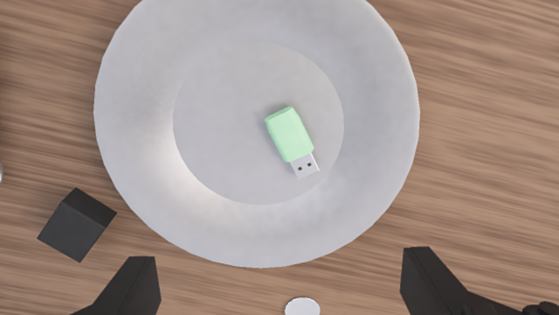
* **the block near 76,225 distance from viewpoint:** 21 cm
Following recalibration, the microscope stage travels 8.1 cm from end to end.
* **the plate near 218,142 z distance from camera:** 20 cm
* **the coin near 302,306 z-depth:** 25 cm
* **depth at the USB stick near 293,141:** 19 cm
